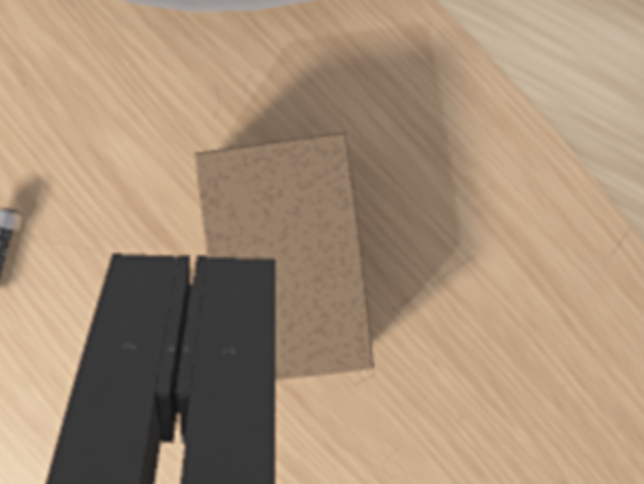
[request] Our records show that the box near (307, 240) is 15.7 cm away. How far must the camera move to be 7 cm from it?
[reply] 8.7 cm.
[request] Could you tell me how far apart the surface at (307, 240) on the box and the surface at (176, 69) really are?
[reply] 6.6 cm.
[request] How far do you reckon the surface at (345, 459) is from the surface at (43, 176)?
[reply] 12.3 cm.
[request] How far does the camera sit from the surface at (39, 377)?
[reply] 18.5 cm.
